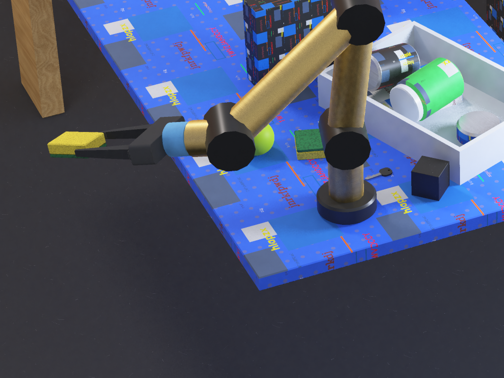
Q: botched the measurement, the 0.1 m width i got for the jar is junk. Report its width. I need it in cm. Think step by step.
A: Depth ≈ 465.9 cm
Edges: (414, 71), (438, 109)
Apparent span = √((438 − 414)² + (109 − 71)²) = 45 px
Focal length ≈ 2480 px
Physical span = depth × apparent span ÷ focal length = 465.9 × 45 ÷ 2480 = 8.5 cm
